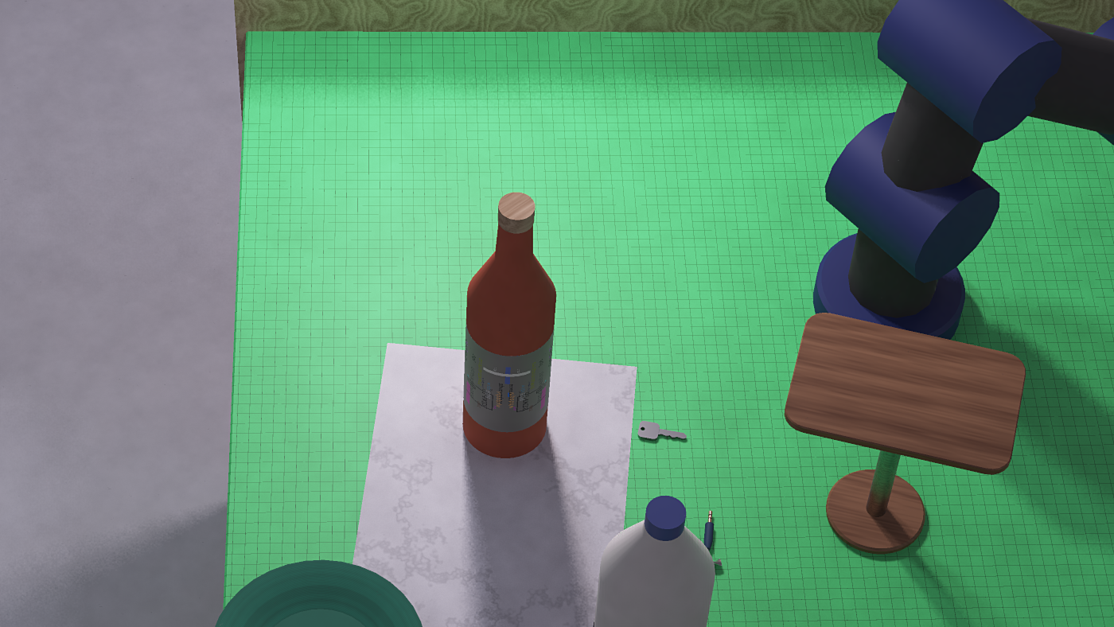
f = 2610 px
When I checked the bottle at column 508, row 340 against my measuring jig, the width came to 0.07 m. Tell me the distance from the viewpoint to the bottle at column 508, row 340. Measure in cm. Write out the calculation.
Physical size: about 7.0 cm (from the question)
Edge pixels: (465, 323), (554, 326)
Size in the image = sqrt((554 - 465)^2 + (326 - 323)^2) = 89 px
Depth = focal length * physical size / size in the image = 2610 * 7.0 / 89 = 205.3 cm
